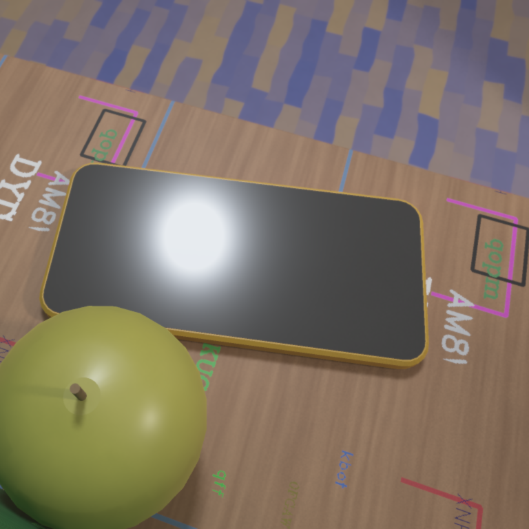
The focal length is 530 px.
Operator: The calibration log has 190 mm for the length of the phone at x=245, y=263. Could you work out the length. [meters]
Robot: 0.19
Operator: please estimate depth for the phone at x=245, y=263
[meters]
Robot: 0.271
